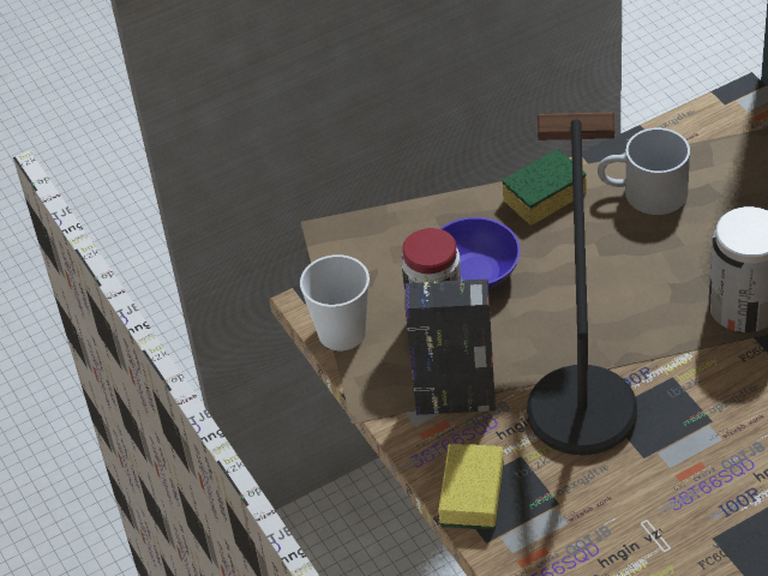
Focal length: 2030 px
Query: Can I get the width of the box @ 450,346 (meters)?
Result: 0.1m
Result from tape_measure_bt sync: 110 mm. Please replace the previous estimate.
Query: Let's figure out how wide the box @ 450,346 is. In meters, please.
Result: 0.11m
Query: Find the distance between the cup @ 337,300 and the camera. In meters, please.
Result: 2.9m
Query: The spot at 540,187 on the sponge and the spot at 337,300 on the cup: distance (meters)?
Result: 0.36m
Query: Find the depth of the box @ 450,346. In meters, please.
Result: 2.69m
